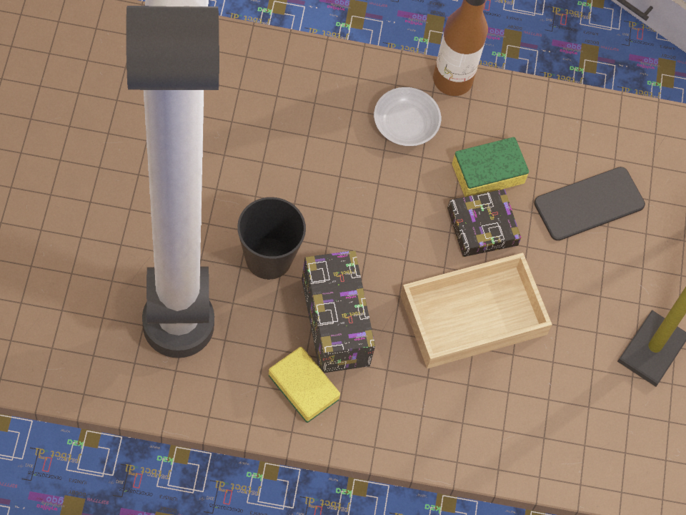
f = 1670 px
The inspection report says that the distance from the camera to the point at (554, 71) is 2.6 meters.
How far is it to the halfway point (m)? 1.3 meters
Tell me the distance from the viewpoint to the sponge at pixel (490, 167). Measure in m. 1.75 meters
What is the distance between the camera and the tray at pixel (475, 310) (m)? 1.7 meters
